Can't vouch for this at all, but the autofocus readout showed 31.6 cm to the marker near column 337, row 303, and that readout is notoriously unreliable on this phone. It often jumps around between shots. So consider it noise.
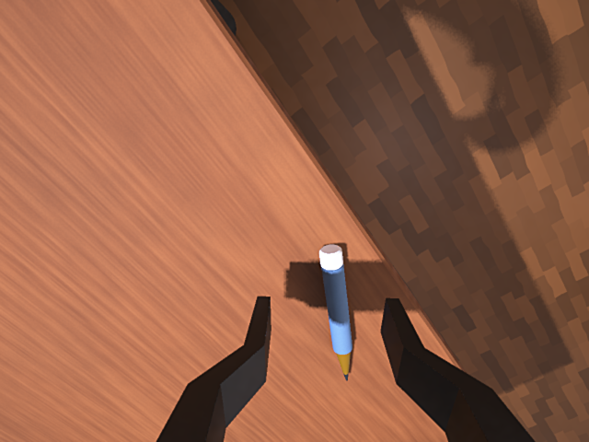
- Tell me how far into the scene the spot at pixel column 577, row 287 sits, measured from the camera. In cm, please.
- 118.6 cm.
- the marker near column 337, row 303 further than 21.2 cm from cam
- No.
